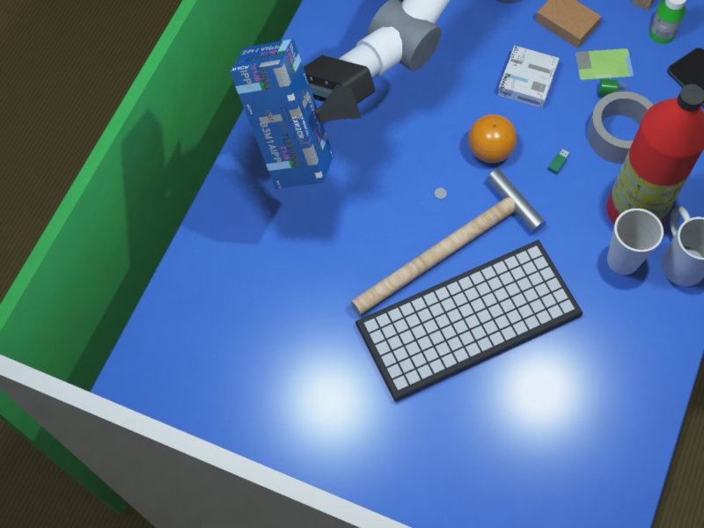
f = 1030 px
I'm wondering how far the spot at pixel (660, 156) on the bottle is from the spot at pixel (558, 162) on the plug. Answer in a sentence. It comes to 0.26 meters.
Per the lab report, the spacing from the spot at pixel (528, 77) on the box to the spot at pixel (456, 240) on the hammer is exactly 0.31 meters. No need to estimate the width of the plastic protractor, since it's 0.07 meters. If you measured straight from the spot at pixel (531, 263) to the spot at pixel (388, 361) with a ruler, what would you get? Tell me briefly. 0.26 meters
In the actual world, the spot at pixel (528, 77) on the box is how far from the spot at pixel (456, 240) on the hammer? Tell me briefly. Based on your figure, 0.31 meters.
